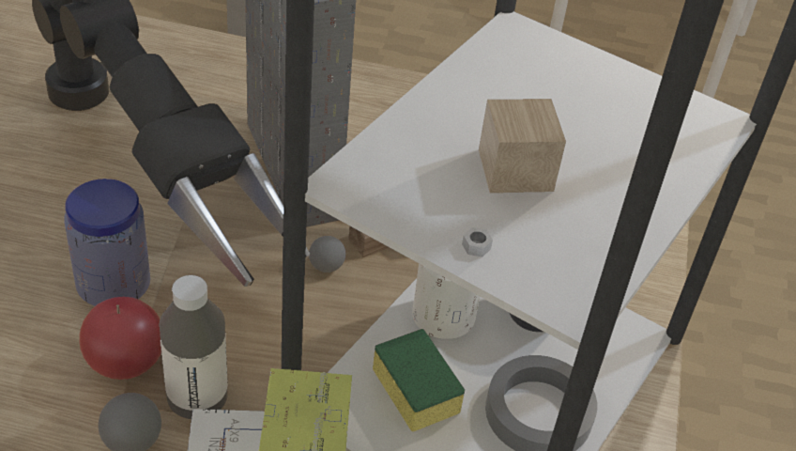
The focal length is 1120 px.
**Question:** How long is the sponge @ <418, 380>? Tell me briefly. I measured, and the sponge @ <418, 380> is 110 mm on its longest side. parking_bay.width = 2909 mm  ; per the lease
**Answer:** Along its longest axis, the sponge @ <418, 380> measures 110 mm.

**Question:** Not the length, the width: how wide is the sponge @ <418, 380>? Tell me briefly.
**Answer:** The span of the sponge @ <418, 380> from edge to edge is 76 mm.

